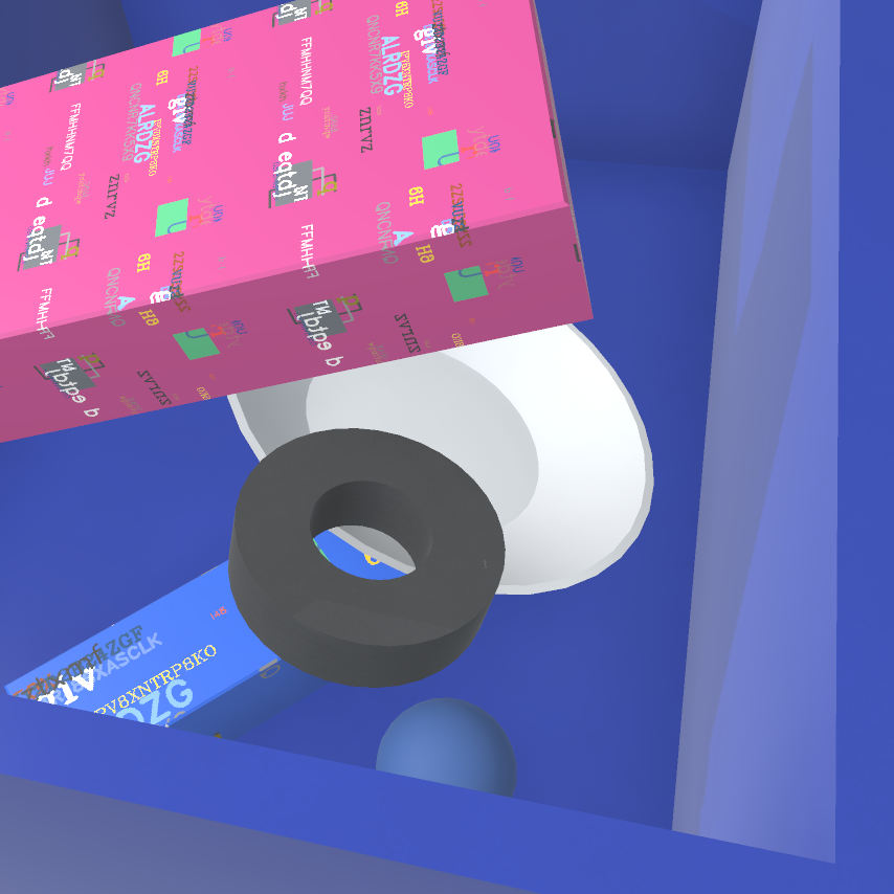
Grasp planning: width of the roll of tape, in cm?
6.7 centimetres
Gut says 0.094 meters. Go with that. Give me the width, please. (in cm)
6.7 centimetres
